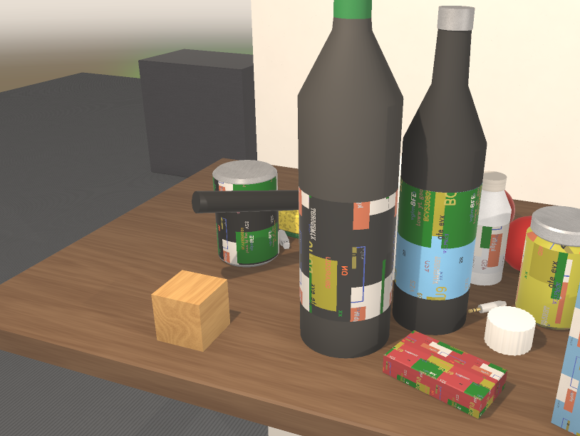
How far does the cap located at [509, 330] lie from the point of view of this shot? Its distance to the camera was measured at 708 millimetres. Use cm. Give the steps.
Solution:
Distance ≈ 70.8 cm (your figure)
So the depth is 70.8 cm.
